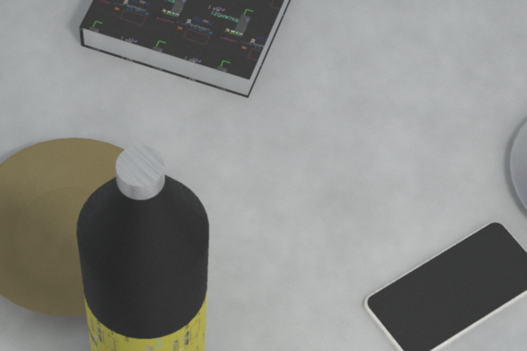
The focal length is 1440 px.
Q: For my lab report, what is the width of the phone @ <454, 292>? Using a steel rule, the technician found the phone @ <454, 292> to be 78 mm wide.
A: 78 mm
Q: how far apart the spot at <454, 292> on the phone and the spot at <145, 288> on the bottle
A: 390 mm
